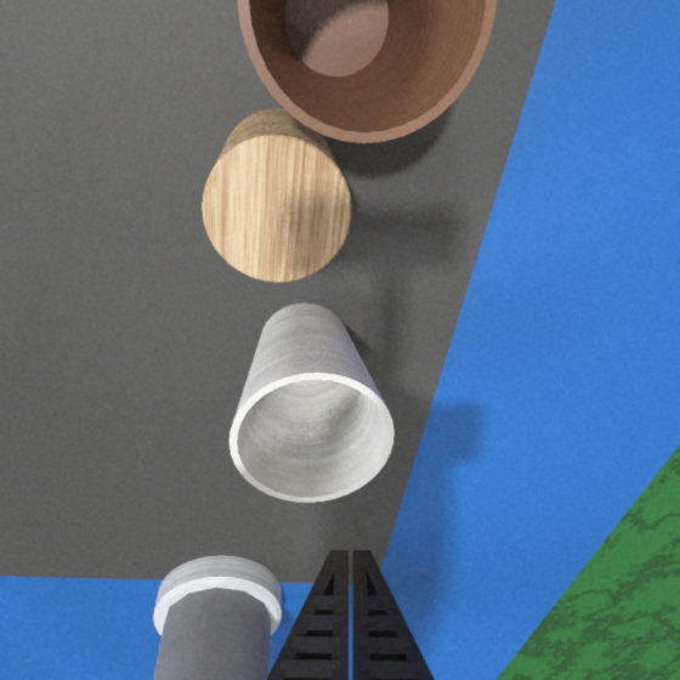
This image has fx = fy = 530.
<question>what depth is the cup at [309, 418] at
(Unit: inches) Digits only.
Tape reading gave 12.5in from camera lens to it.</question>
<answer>12.5</answer>
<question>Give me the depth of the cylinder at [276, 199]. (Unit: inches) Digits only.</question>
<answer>8</answer>
